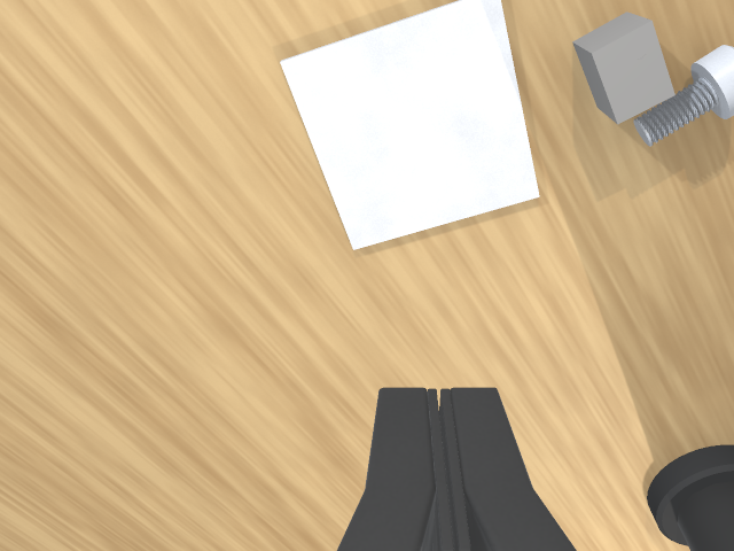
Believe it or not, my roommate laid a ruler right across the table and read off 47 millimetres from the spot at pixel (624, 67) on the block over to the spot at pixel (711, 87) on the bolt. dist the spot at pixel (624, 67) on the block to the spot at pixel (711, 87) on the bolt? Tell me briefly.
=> I get 47 millimetres.
